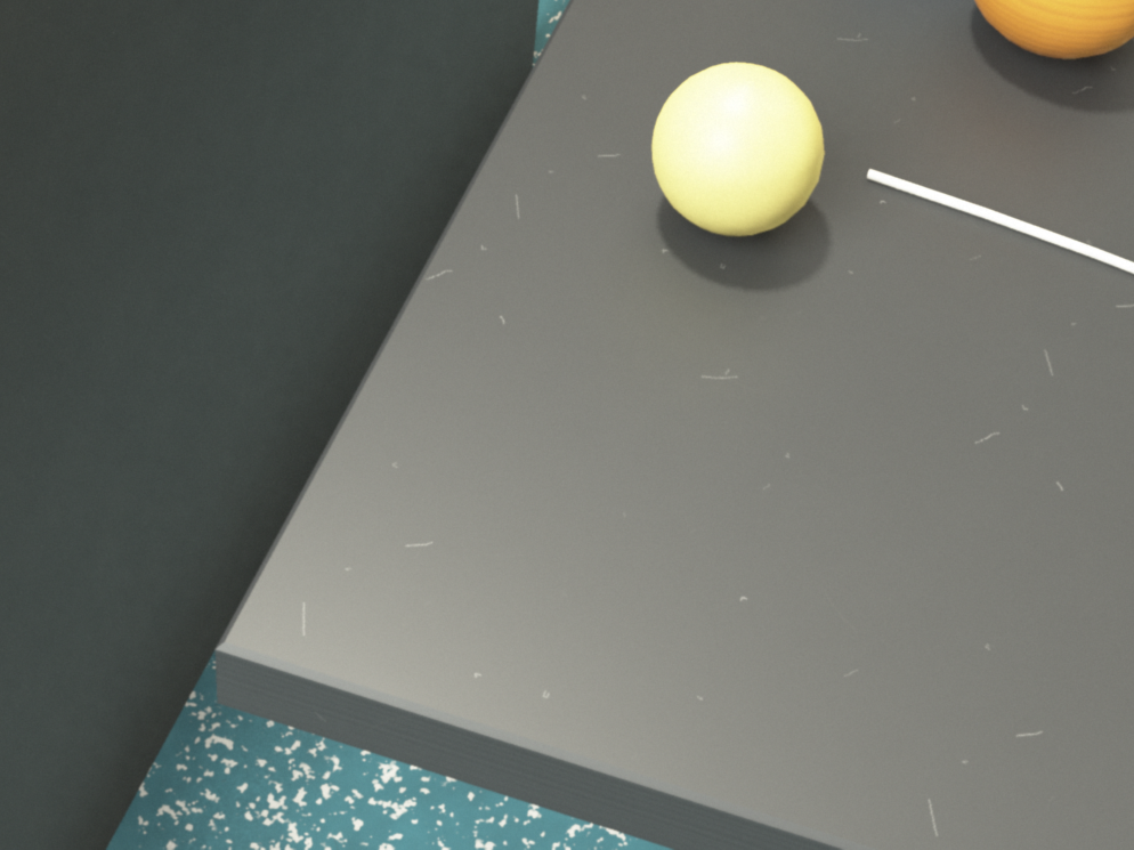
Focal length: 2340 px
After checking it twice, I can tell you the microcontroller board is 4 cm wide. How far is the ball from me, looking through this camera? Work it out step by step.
Real size ≈ 5.5 cm
Edges: (653, 149), (823, 149)
Apparent size = 823 - 653 = 170 px
Distance = focal length × real size / apparent size = 2340 × 5.5 / 170 = 75.7 cm
